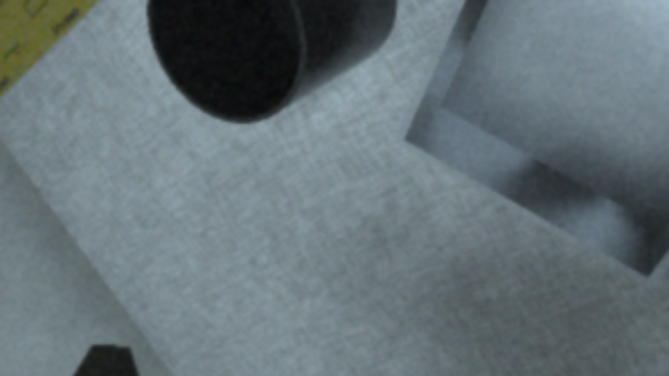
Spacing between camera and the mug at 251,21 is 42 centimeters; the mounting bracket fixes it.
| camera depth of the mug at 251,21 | 42 centimeters |
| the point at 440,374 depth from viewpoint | 50 centimeters |
